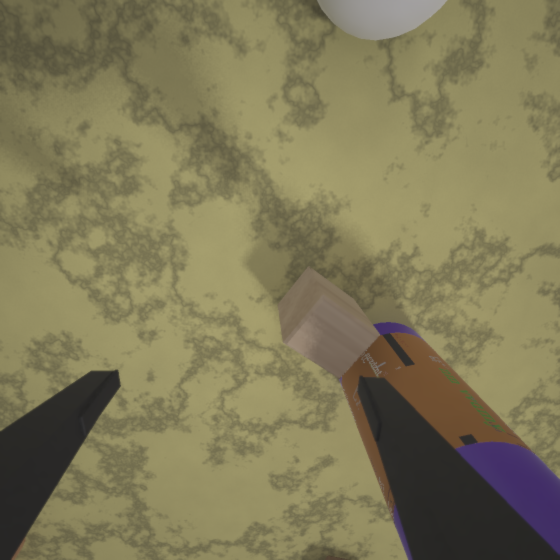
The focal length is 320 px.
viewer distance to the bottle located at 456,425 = 0.13 m
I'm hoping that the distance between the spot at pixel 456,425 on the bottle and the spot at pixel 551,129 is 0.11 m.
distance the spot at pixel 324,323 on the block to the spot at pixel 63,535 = 0.294 m
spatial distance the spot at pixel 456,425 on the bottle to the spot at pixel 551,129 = 0.176 m
